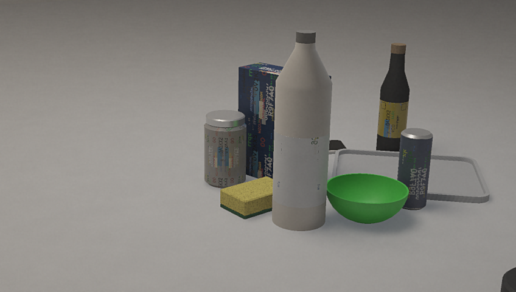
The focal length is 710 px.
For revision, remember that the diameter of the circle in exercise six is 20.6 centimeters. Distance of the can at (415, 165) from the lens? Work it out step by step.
Physical size ≈ 13.9 cm
Opposite edges: (409, 209), (417, 128)
Size in the image = √((417 − 409)² + (209 − 128)²) = 81 px
Distance = focal length × physical size ÷ size in the image = 710 × 13.9 ÷ 81 = 121.8 cm
